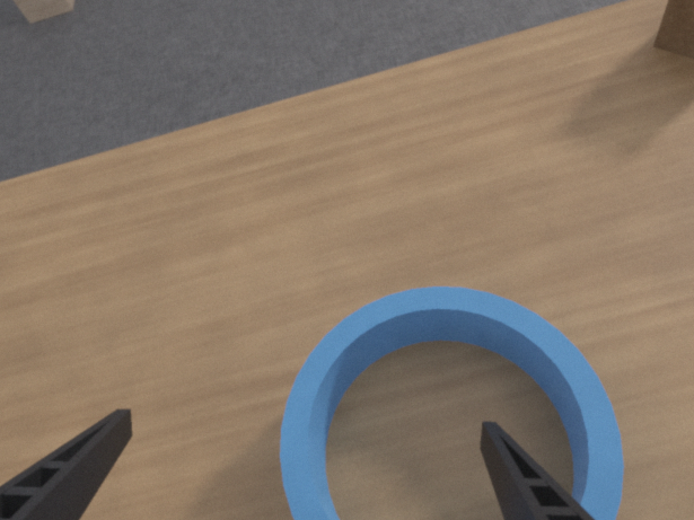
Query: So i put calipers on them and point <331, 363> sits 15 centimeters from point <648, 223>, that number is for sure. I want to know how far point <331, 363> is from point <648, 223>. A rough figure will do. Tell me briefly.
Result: 15 centimeters
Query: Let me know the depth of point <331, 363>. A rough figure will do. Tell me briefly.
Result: Depth: 20 centimeters.
